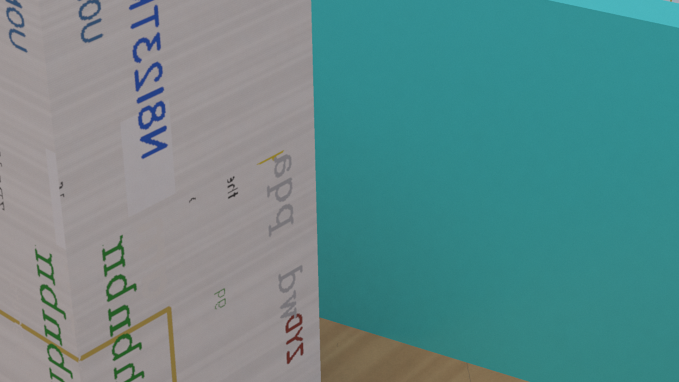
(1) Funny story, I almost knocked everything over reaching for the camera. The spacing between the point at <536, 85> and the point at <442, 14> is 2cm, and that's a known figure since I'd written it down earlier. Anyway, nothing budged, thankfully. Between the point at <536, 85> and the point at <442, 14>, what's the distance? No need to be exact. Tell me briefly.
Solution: Straight line: 2cm.
